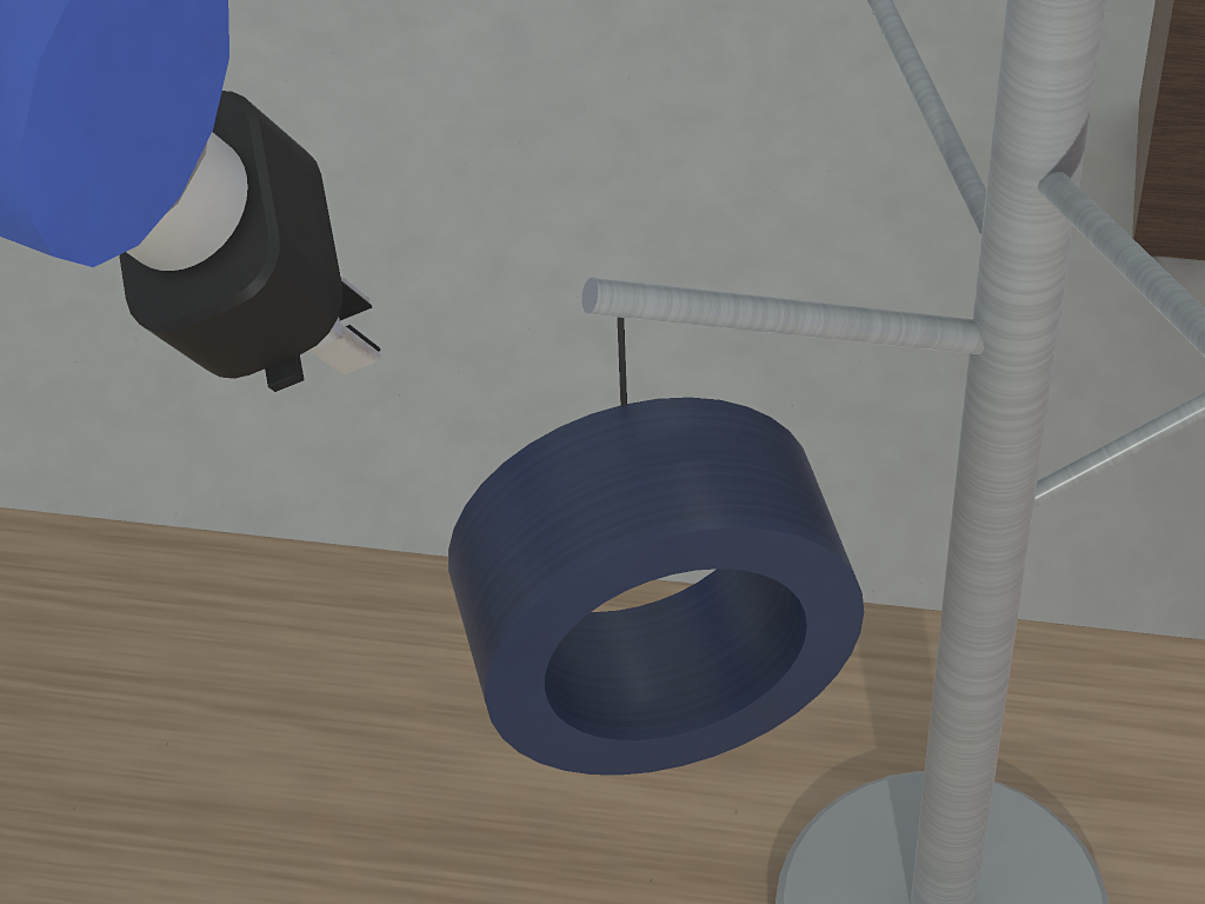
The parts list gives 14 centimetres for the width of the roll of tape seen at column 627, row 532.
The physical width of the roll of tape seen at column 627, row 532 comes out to 14 centimetres.
